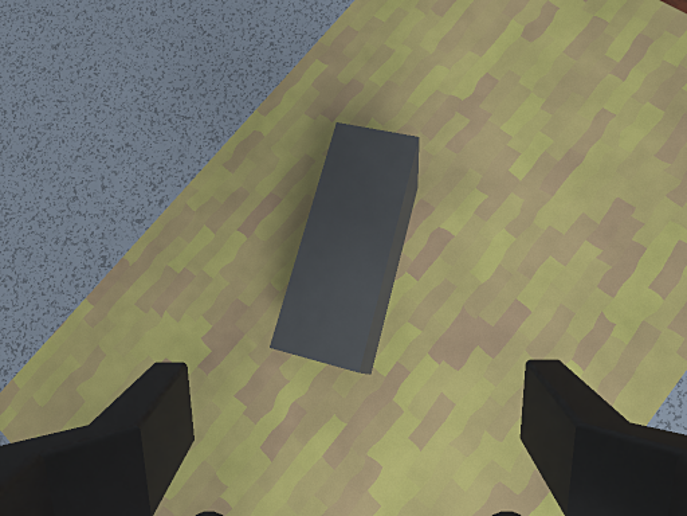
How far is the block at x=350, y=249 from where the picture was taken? I'd say 273 millimetres.
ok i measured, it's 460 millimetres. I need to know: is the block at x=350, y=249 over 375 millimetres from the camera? yes
